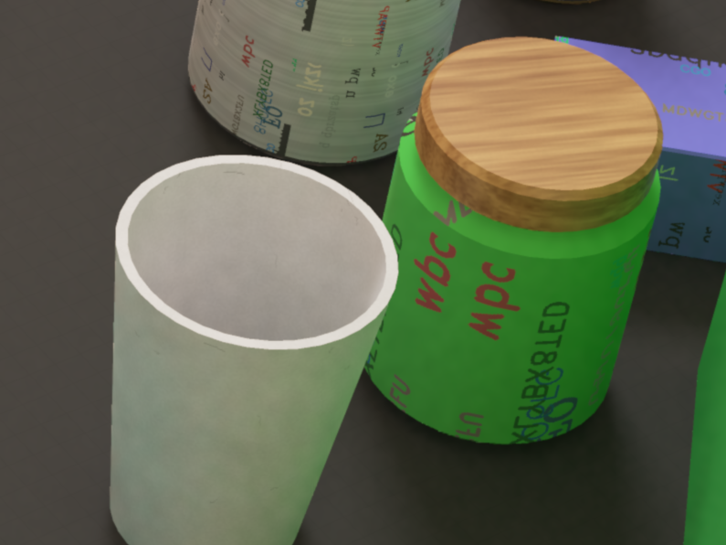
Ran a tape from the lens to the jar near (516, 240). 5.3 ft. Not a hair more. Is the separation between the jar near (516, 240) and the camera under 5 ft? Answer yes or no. no
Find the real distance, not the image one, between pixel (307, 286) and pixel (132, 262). 0.2 ft
